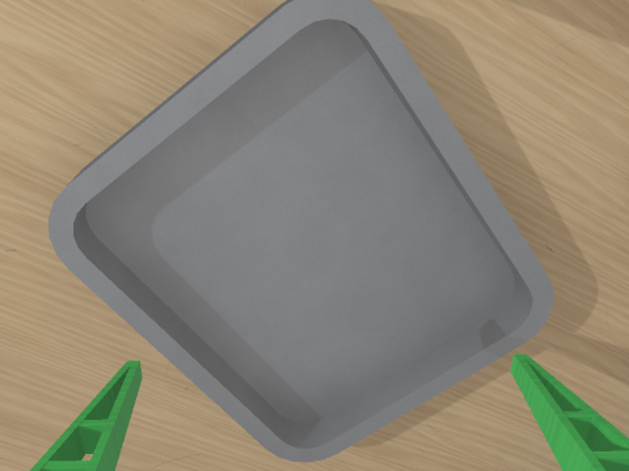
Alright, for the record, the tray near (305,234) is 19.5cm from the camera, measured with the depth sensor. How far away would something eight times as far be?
156cm
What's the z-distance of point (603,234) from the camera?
~21.2cm
